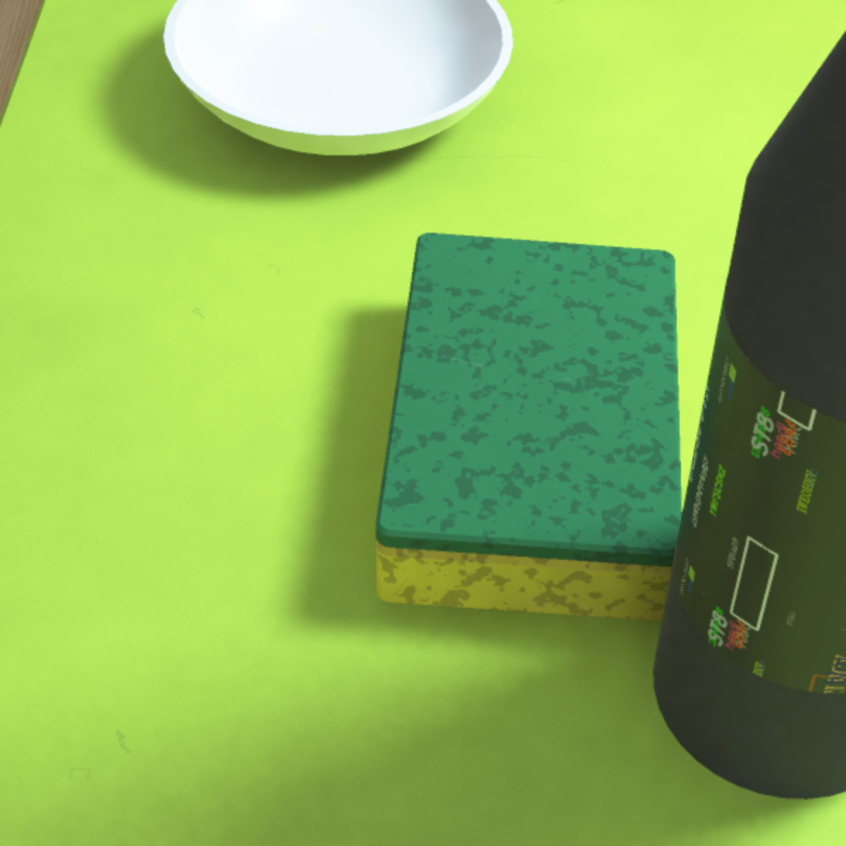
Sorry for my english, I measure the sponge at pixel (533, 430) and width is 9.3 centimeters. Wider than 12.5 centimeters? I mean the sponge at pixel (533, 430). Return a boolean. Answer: false
